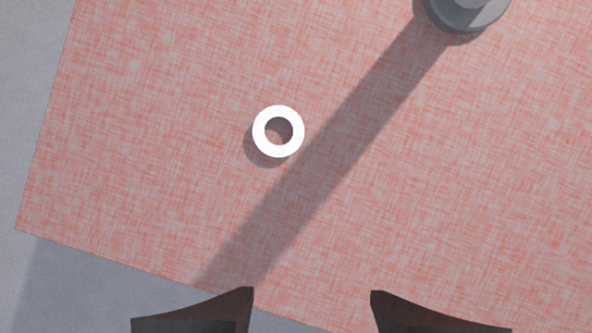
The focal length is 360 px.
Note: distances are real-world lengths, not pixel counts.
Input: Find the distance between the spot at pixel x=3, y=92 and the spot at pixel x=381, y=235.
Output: Just about 52.1 in.
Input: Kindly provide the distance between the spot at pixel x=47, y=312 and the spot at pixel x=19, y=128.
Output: Straight line: 25.5 in.
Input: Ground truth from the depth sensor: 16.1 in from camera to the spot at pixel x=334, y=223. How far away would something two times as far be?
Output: Going by the figure you gave, it's 32.2 in.
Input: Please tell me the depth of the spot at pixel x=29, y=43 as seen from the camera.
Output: The camera is 44.8 in from the spot at pixel x=29, y=43.
